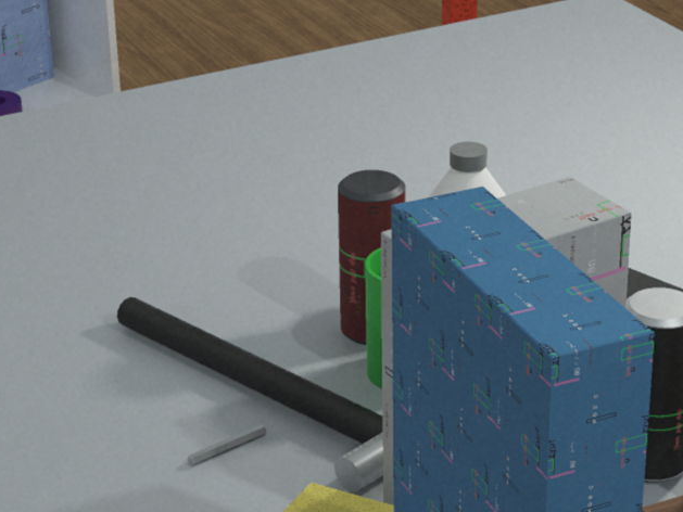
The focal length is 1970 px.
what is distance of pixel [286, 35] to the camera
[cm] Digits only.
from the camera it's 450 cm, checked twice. 450
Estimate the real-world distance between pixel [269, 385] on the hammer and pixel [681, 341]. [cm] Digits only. 34.7
